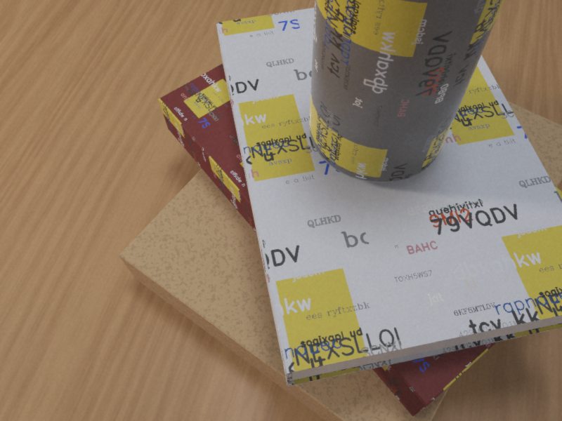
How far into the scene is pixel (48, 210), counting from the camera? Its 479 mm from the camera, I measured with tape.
479 mm
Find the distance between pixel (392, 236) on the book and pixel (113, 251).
261 mm
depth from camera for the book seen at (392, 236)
315 mm
